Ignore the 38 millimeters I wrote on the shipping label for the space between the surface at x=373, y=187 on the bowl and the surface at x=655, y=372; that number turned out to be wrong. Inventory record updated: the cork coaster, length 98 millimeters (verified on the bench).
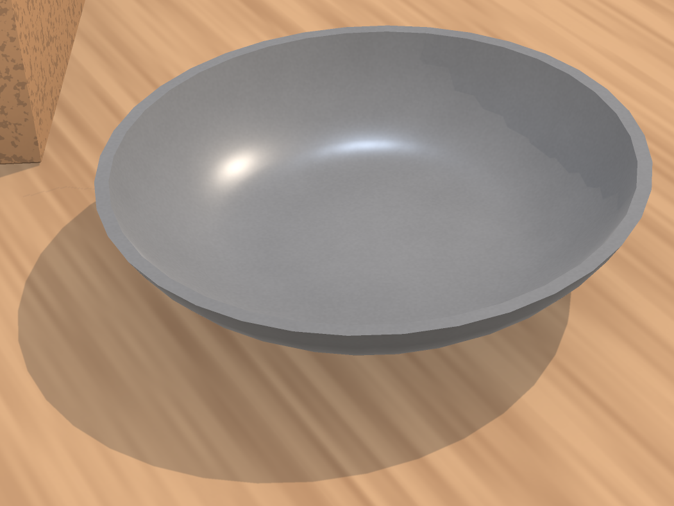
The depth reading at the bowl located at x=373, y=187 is 356 millimeters.
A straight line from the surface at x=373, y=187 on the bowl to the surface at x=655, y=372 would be 82 millimeters long.
